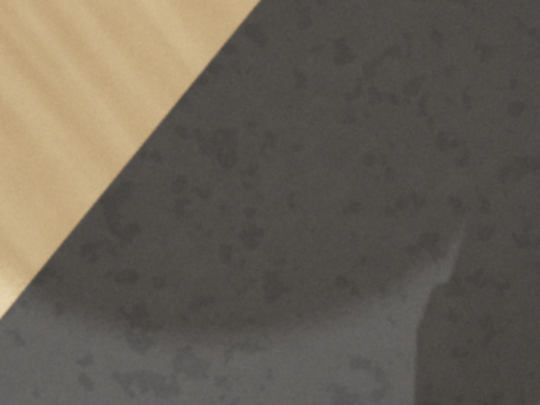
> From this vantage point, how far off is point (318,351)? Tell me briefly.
Maybe 13.8 centimetres.
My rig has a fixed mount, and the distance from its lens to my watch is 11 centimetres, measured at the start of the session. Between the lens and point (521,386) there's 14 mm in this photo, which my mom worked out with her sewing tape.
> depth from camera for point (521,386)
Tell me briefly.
That 14 mm doesn't fit this picture. I'd estimate 14.1 centimetres.
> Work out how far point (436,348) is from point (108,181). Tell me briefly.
That's roughly 5.1 centimetres.
